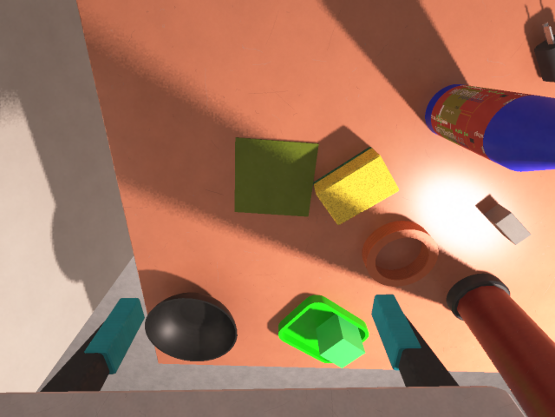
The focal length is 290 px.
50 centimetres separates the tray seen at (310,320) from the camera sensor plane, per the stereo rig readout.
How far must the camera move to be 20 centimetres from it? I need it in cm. That would be 30 centimetres.
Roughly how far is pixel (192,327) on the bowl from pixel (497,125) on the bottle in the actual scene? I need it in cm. Straight line: 50.7 centimetres.
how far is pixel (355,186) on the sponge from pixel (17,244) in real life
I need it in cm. It comes to 53.3 centimetres.
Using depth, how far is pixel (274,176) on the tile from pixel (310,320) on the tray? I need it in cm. 27.2 centimetres
